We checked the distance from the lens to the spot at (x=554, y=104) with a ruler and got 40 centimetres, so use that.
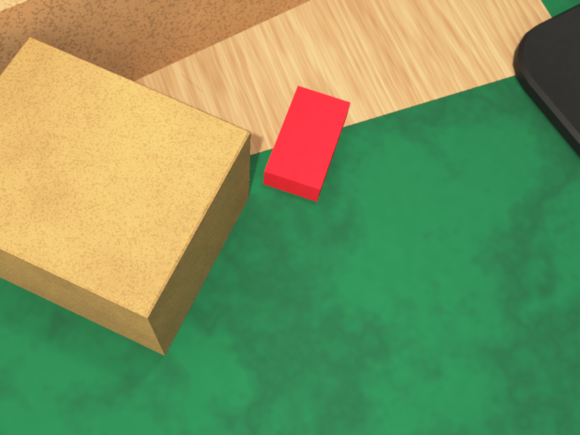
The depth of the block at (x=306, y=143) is 37.4 centimetres.
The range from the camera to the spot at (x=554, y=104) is 40 centimetres.
